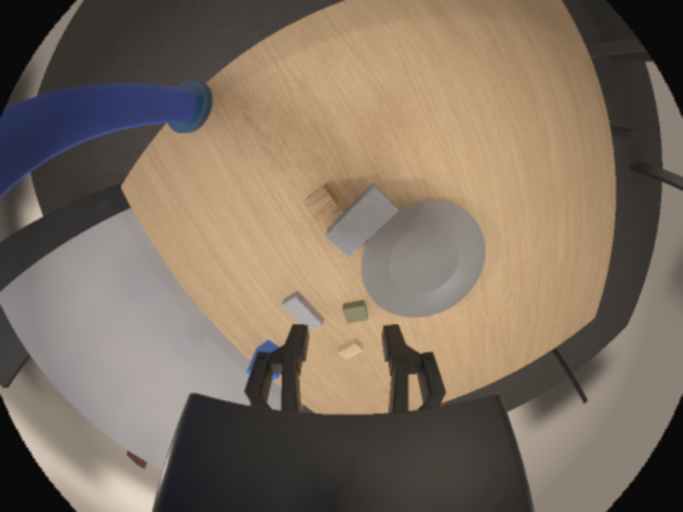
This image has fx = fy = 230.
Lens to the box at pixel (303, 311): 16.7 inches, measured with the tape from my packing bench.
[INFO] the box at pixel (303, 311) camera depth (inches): 16.7
